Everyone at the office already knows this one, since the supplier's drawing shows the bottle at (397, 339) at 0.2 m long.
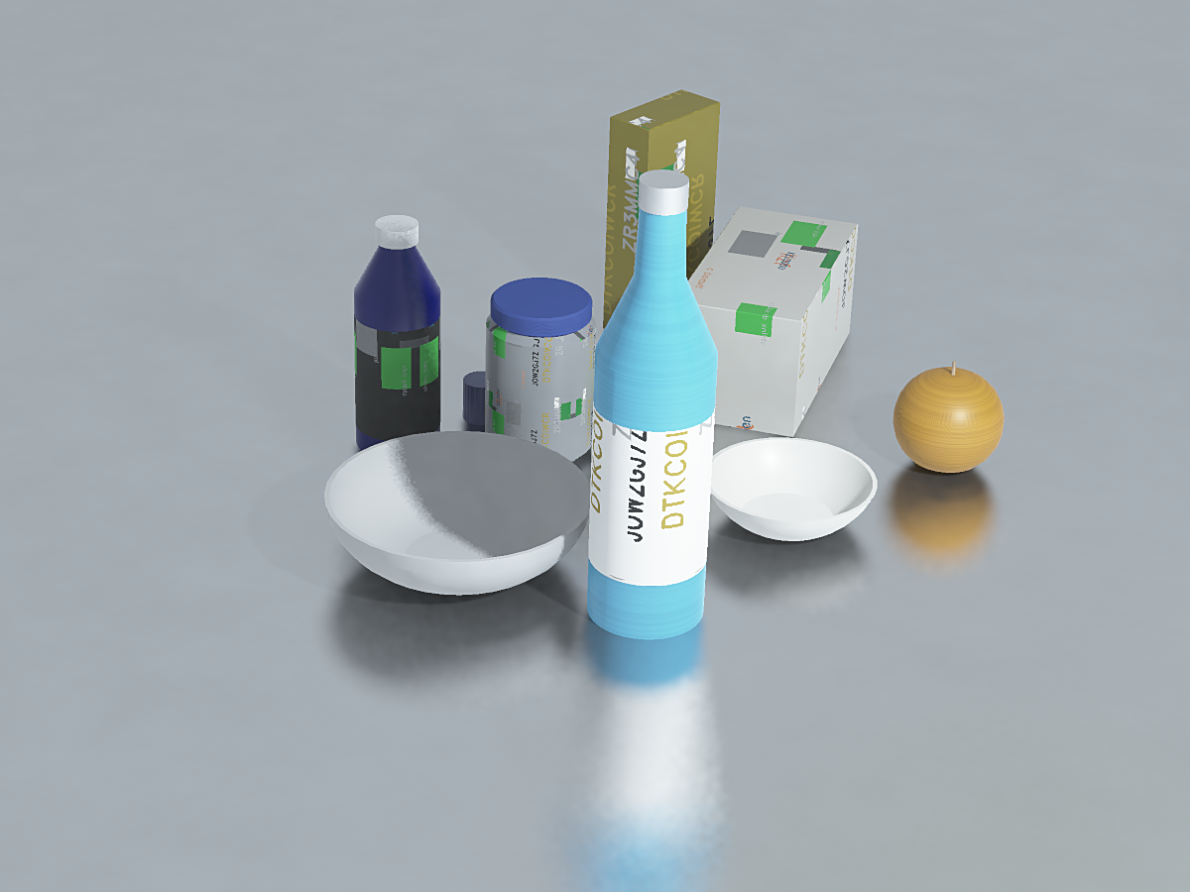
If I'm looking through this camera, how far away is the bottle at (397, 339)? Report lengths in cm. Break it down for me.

Physical size ≈ 20.0 cm, as given
Edges: (397, 215), (397, 437)
Size in pixels = 437 - 215 = 222 px
Focal length ≈ 2690 px
Depth = focal length × physical size / size in pixels = 2690 × 20.0 / 222 = 242.3 cm
